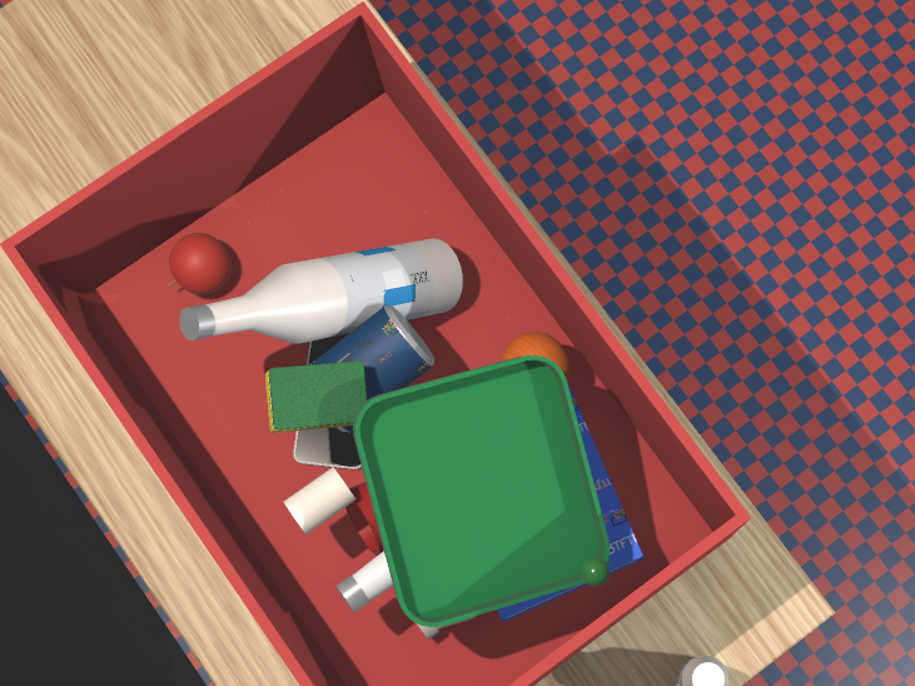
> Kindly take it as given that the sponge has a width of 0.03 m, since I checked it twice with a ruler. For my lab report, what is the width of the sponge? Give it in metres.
0.03 m
